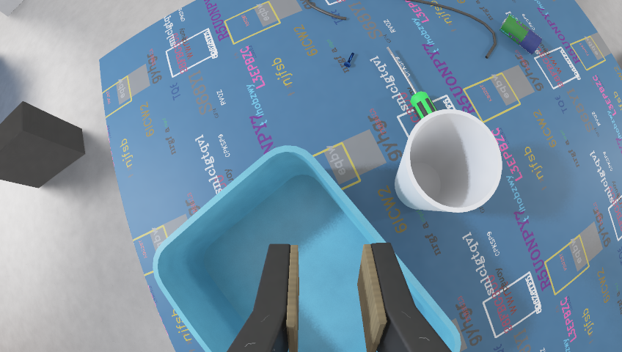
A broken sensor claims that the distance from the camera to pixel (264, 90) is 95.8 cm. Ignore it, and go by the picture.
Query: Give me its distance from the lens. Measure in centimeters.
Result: roughly 32.5 cm
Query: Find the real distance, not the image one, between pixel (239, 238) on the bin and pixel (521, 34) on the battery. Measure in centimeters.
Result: roughly 38.8 cm
